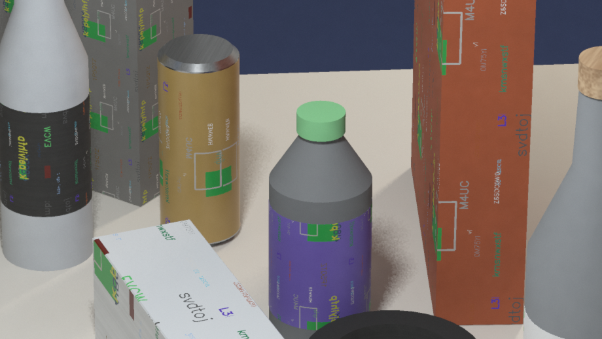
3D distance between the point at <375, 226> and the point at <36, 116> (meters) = 0.25
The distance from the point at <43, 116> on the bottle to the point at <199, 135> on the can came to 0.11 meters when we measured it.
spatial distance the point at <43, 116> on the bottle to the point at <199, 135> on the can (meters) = 0.11
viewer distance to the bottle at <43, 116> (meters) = 2.15
